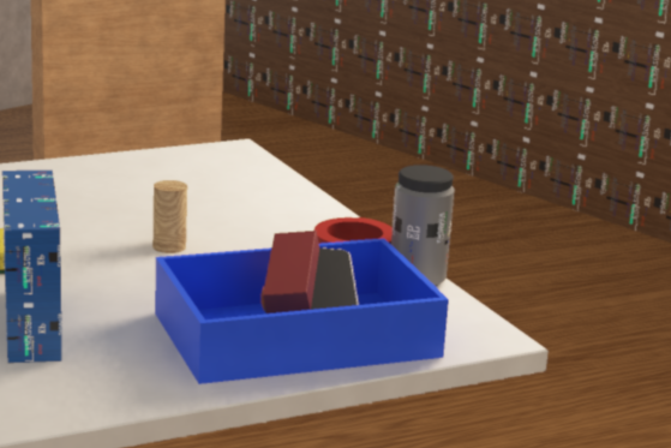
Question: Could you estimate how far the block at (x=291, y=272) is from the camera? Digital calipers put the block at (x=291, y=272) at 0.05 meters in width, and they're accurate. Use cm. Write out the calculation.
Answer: Physical size: about 5.0 cm (from the question)
Endpoints: (268, 268), (314, 275)
Apparent size = sqrt((314 - 268)^2 + (275 - 268)^2) = 47 px
Focal length: about 1540 px
Distance = focal length * physical size / apparent size = 1540 * 5.0 / 47 = 163.8 cm
